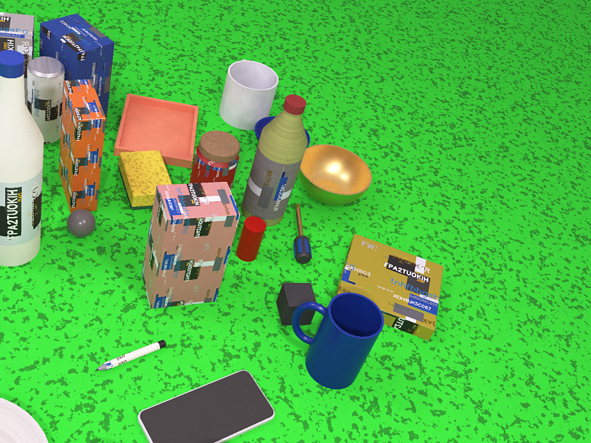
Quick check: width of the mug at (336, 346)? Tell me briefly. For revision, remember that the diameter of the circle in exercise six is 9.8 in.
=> My estimate is 4.1 in.
